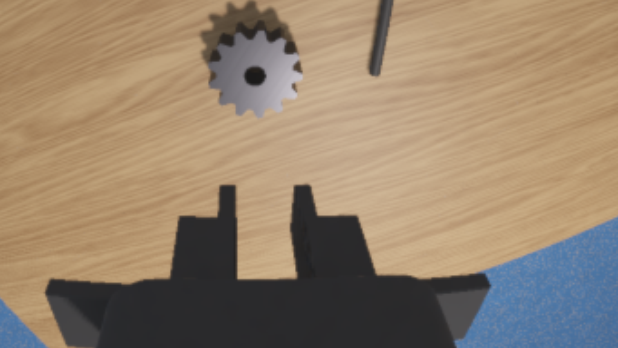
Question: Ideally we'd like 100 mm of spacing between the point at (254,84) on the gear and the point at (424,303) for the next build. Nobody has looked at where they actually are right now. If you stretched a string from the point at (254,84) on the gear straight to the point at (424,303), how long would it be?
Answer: 182 mm.

